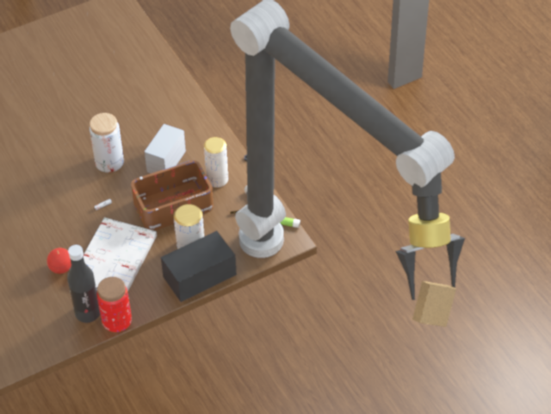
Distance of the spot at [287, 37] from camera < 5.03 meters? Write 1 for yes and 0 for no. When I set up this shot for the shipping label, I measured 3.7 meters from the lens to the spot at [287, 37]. 1
